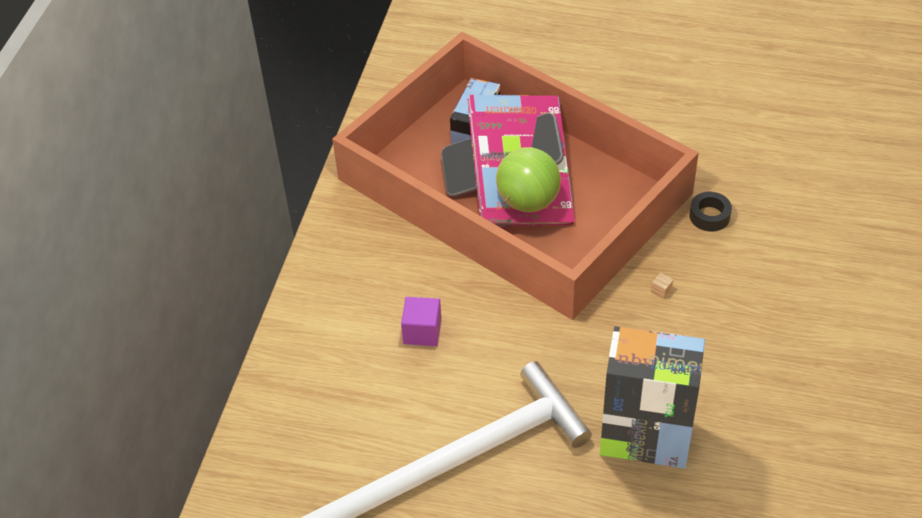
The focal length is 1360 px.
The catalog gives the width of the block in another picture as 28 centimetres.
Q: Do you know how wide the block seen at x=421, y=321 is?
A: Probably around 4 centimetres.
